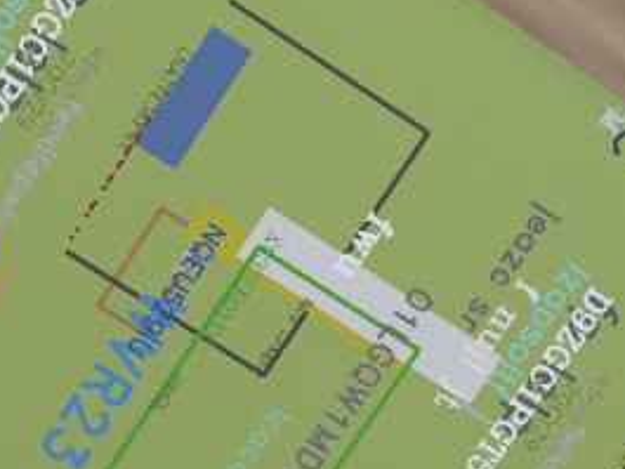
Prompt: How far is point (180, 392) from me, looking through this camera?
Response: 5.8 inches

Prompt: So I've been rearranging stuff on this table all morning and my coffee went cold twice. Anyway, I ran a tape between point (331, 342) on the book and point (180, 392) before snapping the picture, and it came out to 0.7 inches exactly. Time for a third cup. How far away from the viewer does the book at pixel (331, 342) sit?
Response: 5.7 inches

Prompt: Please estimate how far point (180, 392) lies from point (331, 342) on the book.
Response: 0.7 inches

